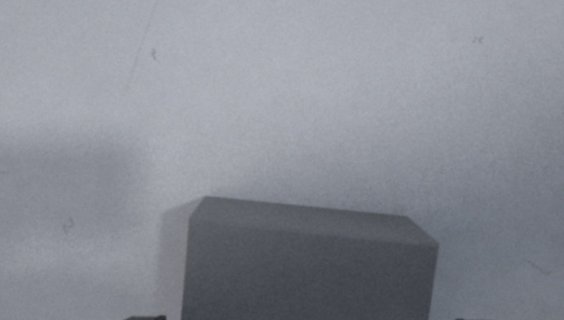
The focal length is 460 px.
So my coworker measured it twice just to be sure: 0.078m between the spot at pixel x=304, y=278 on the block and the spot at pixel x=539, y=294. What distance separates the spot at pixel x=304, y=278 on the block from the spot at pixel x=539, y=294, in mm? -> 78 millimeters
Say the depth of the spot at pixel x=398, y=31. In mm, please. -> It's 131 millimeters away.
